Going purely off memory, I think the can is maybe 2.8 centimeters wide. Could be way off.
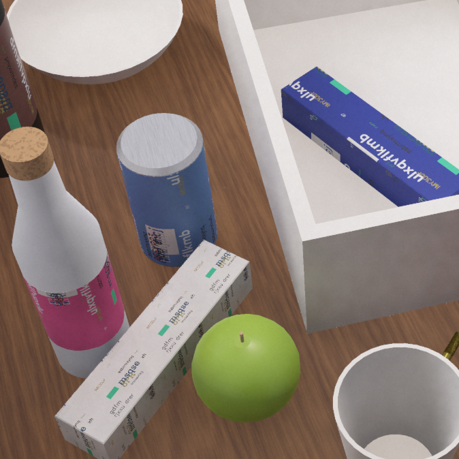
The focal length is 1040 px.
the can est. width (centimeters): 6.4
